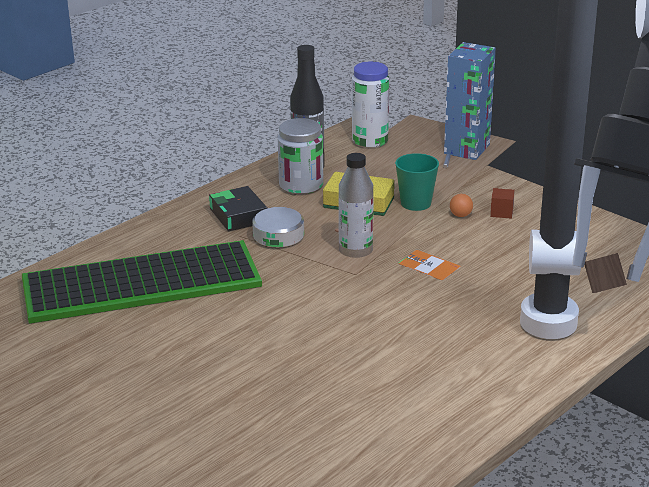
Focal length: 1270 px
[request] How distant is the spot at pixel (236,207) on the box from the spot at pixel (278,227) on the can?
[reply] 0.4 ft
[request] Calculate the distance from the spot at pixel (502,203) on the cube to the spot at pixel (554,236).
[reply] 1.2 ft
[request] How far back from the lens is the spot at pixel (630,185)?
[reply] 8.3 ft
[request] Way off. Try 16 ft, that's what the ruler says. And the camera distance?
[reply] 16 ft
